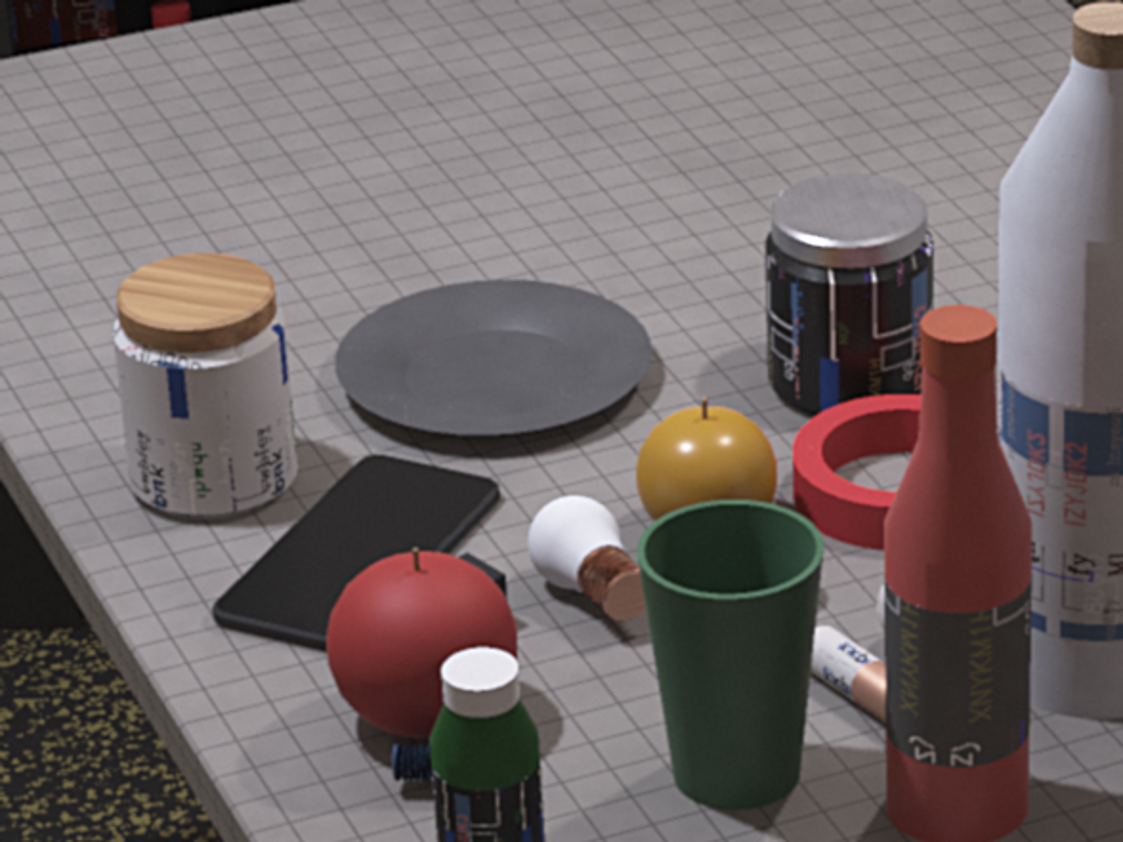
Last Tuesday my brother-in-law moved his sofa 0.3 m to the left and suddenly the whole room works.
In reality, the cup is 0.07 m wide.
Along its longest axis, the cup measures 0.13 m.
